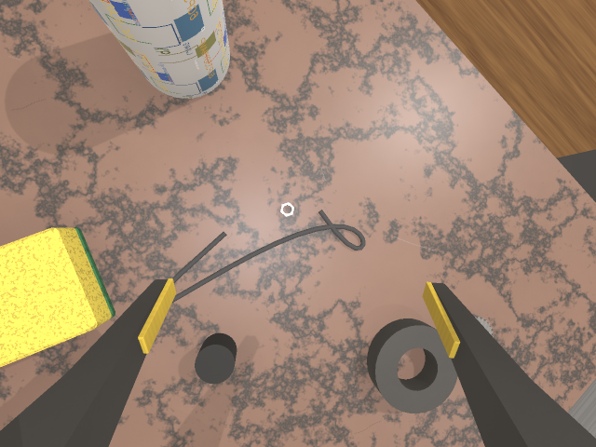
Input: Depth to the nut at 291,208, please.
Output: 253 mm
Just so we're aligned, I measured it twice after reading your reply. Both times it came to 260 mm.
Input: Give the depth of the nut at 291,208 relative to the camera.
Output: 260 mm
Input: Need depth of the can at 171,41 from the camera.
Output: 176 mm
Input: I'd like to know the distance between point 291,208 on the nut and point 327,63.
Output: 121 mm
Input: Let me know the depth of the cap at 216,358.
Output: 232 mm
